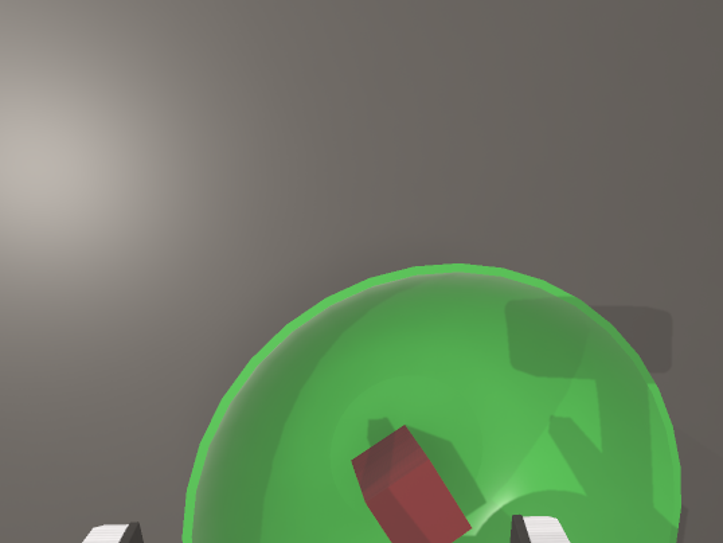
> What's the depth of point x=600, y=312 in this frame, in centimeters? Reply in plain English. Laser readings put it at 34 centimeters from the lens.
The camera sees point x=600, y=312 at a depth of 34 centimeters.
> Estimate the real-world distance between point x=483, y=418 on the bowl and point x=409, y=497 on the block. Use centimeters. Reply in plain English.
The Euclidean distance from point x=483, y=418 on the bowl to point x=409, y=497 on the block measures 7.8 centimeters.
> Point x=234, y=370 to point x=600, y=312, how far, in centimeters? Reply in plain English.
The distance from point x=234, y=370 to point x=600, y=312 is 21.5 centimeters.
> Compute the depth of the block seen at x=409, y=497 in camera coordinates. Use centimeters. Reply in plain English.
The camera sees the block seen at x=409, y=497 at a depth of 26.8 centimeters.
